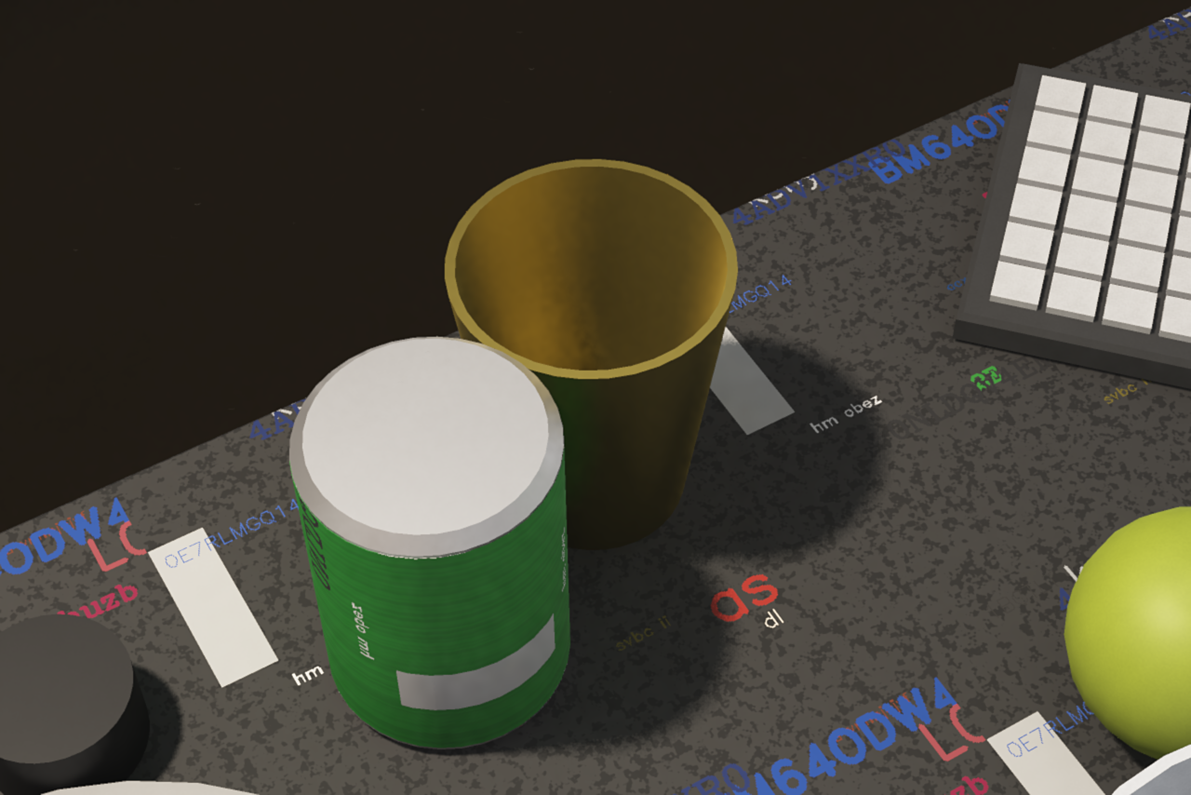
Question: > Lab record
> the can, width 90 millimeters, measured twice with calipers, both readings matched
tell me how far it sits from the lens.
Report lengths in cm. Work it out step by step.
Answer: Actual span = 9.0 cm, as given
Opposite edges: (306, 547), (565, 539)
Apparent span = sqrt((565 - 306)**2 + (547 - 539)**2) = 259 px
Focal length ~ 2170 px
Depth = focal length * actual span / apparent span = 2170 * 9.0 / 259 = 75.4 cm
